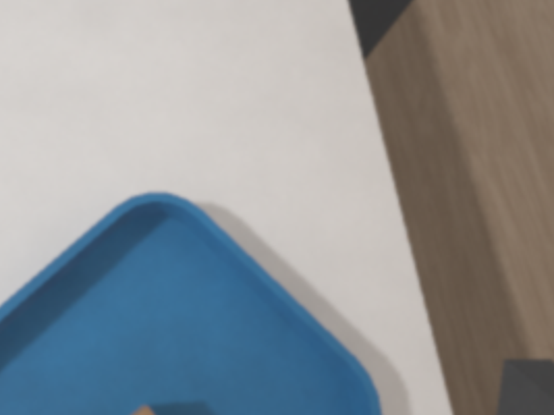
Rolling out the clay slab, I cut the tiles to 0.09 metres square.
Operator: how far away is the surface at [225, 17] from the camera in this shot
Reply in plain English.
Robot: The camera is separated from the surface at [225, 17] by 0.449 metres.
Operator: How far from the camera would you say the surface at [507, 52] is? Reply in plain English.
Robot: The distance from the camera to the surface at [507, 52] is 0.682 metres.
